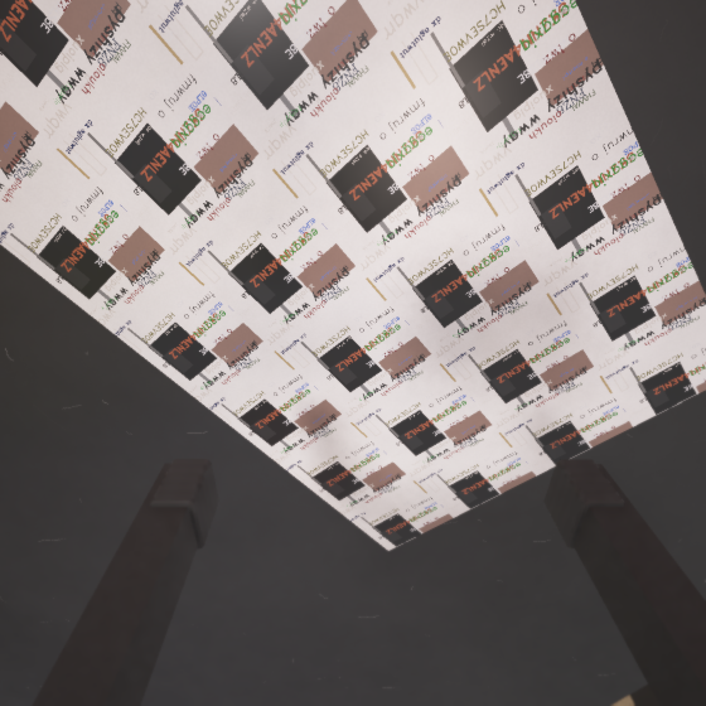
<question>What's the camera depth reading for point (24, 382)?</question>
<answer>approx. 0.2 m</answer>
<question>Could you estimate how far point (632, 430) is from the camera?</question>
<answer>approx. 0.215 m</answer>
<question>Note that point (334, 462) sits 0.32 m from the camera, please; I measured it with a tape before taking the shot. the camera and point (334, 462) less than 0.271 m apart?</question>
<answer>no</answer>
